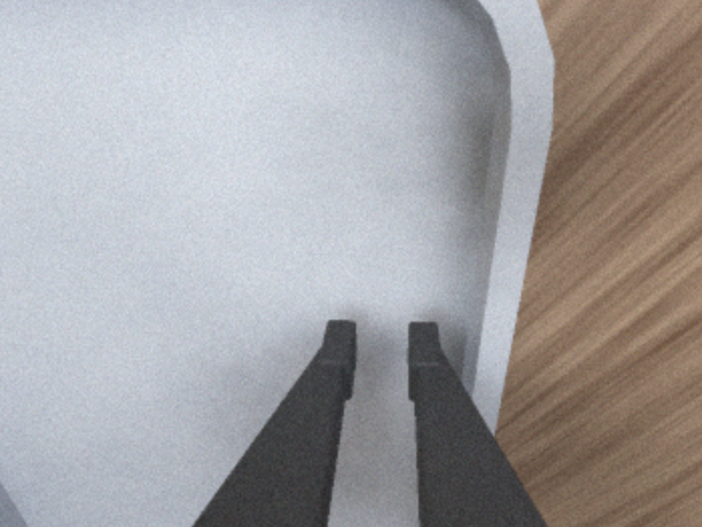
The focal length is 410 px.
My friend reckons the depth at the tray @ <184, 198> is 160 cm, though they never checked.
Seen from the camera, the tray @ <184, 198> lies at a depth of 10.3 cm.
